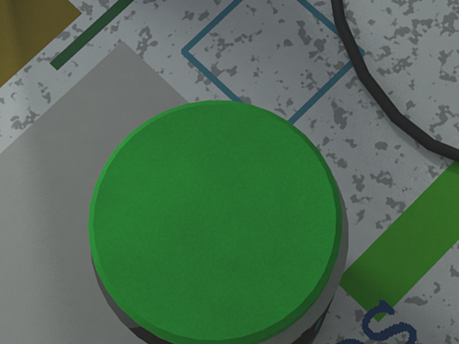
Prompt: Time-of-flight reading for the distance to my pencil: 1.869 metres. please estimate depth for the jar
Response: ~0.258 metres

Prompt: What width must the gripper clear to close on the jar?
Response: ~0.082 metres

